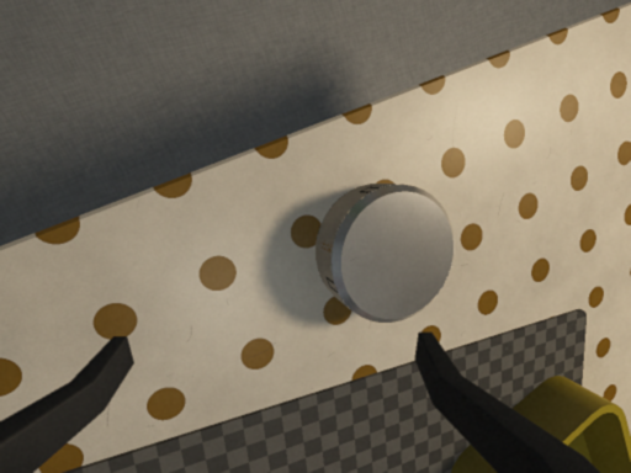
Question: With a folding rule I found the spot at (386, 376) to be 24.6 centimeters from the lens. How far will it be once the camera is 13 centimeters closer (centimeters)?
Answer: 11.6 centimeters

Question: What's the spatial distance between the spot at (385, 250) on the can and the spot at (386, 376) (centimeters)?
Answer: 10.6 centimeters

